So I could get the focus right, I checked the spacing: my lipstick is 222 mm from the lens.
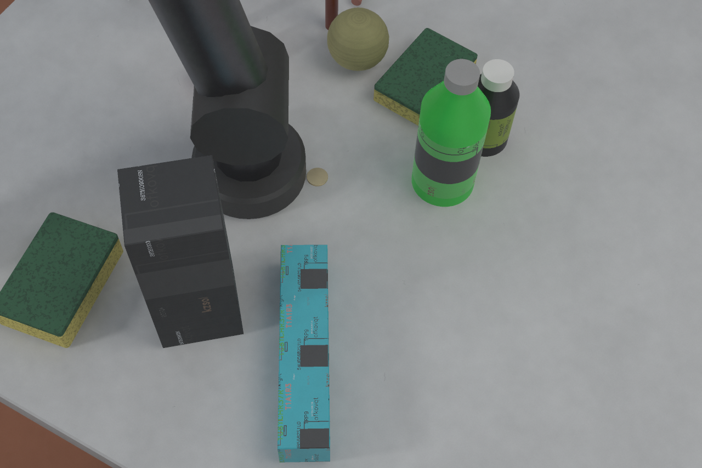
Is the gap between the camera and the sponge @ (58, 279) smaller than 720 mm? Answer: no
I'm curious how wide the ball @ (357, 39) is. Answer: I'd say 65 mm.
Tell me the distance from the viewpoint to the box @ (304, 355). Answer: Its depth is about 820 mm.
